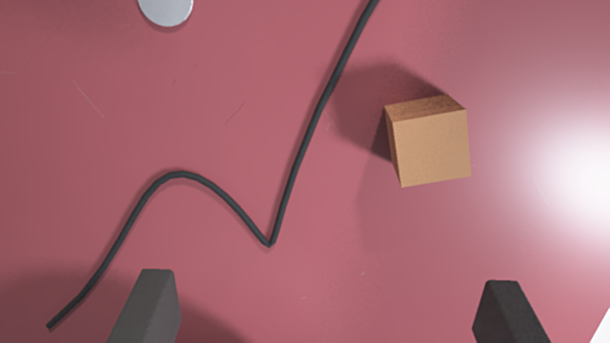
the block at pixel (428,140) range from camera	18.6 cm
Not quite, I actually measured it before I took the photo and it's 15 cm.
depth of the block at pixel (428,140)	15 cm
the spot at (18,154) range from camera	18.6 cm
